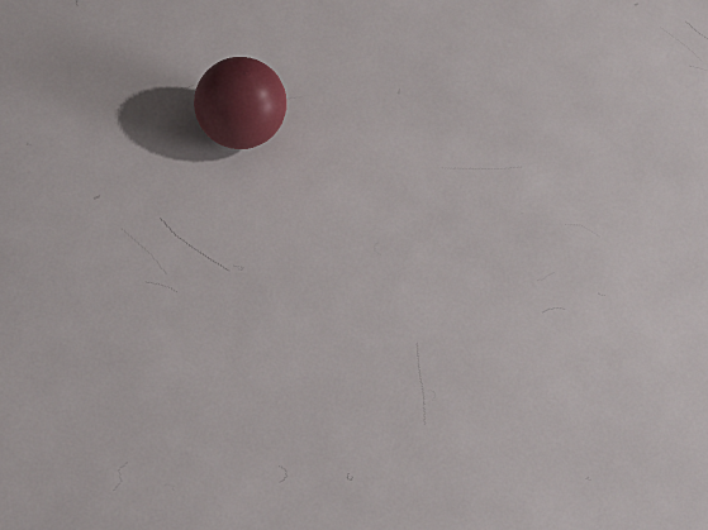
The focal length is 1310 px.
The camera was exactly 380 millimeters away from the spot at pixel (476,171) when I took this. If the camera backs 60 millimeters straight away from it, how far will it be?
440 millimeters.
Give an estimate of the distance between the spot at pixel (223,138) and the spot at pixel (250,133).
8 millimeters.
